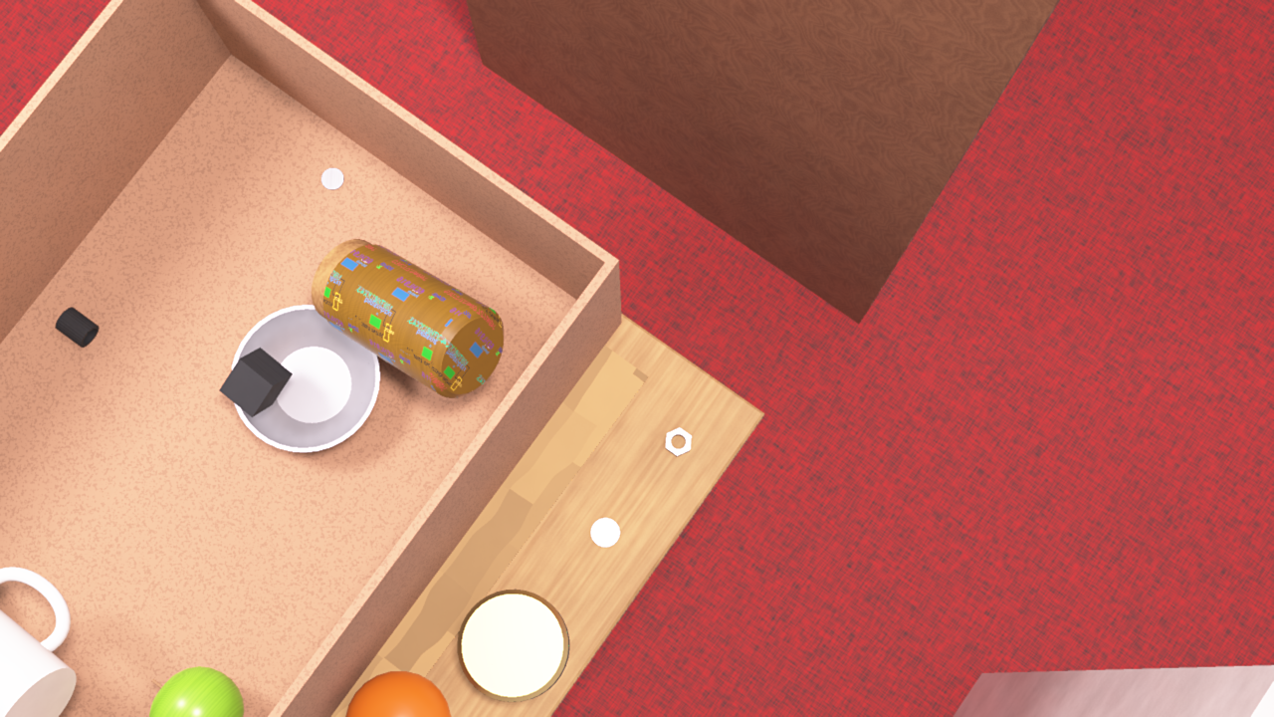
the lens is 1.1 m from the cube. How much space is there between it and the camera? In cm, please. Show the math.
Distance from the camera ≈ 110.0 cm (your figure)
There's nothing to calculate: the depth is 110.0 cm.
